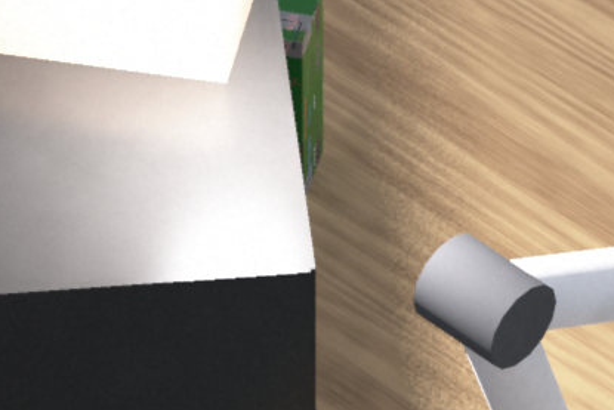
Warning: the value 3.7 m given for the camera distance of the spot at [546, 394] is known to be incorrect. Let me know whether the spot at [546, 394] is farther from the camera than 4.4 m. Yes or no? No
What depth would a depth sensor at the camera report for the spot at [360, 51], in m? 3.8 m
